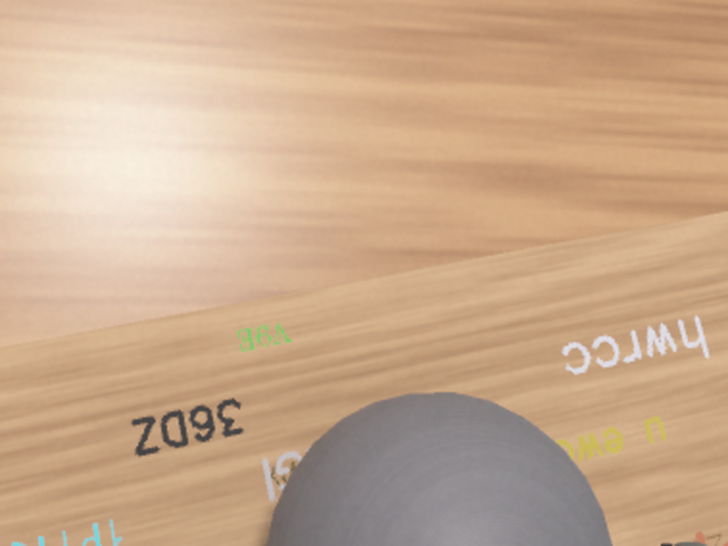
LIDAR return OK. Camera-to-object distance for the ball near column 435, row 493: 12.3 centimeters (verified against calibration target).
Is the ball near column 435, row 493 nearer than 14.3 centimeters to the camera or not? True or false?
true
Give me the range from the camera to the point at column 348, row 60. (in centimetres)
18.4 centimeters
